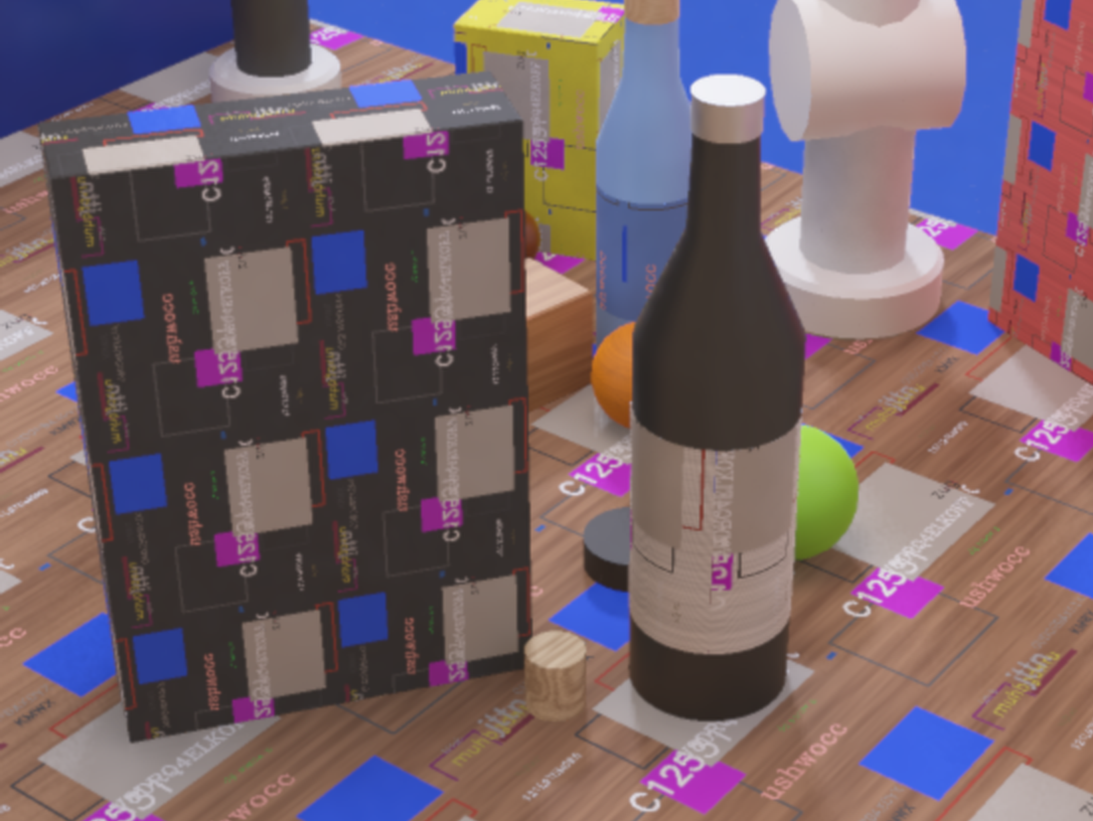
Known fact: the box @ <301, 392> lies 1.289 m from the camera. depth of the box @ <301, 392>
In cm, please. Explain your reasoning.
Depth ≈ 128.9 cm (as stated)
So the depth is 128.9 cm.
